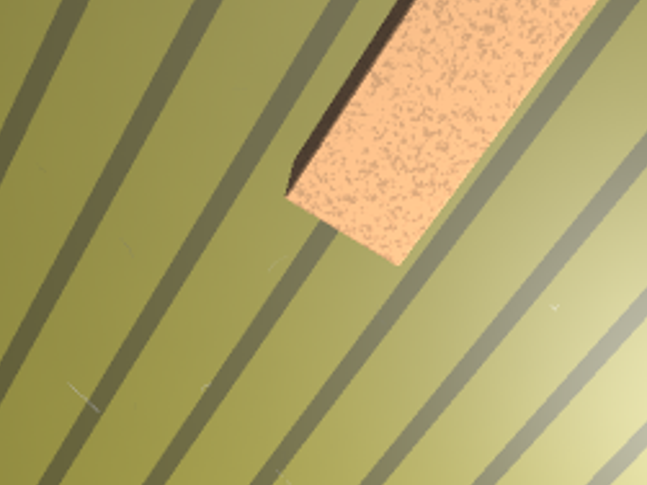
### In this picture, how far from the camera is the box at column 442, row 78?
The depth of the box at column 442, row 78 is 357mm.

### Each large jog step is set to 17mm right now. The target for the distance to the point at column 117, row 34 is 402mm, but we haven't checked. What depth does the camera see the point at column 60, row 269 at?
The distance from the camera to the point at column 60, row 269 is 440mm.

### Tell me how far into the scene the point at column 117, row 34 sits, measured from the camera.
The distance from the camera to the point at column 117, row 34 is 399mm.

